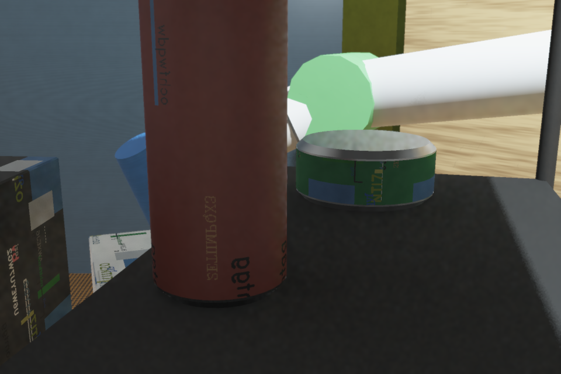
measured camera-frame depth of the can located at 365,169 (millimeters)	335
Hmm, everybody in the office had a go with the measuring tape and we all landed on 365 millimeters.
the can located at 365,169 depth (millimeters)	365
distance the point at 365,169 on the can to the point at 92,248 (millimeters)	300
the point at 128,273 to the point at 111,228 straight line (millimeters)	2736
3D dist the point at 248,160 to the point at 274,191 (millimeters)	20
